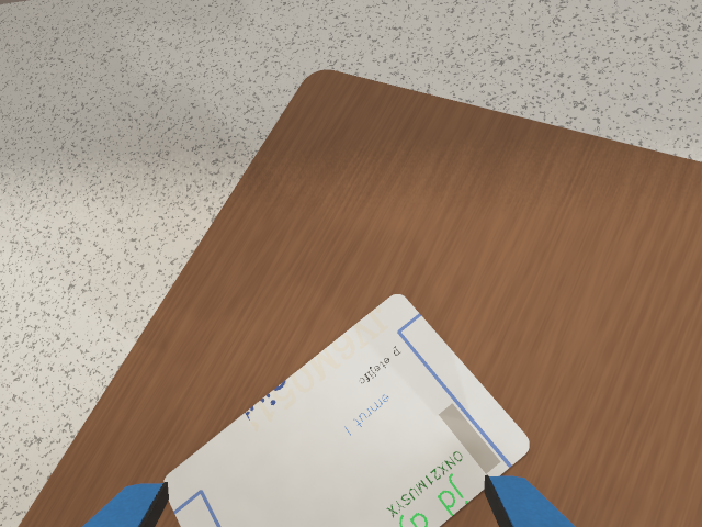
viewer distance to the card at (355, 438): 13.9 cm
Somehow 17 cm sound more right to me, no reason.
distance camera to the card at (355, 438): 13.9 cm
